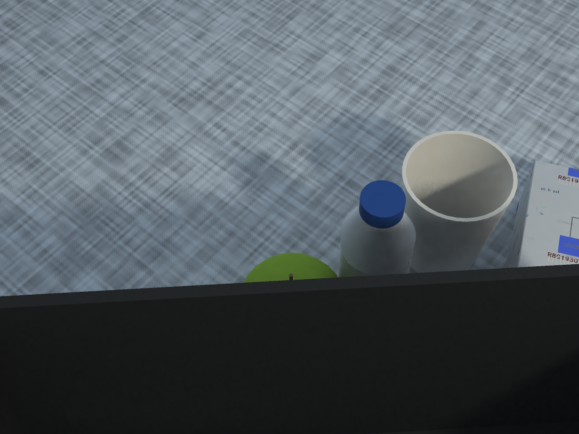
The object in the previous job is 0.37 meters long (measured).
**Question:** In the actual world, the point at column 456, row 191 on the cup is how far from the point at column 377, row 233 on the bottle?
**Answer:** 0.136 meters

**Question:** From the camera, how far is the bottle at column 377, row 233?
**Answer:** 0.517 meters

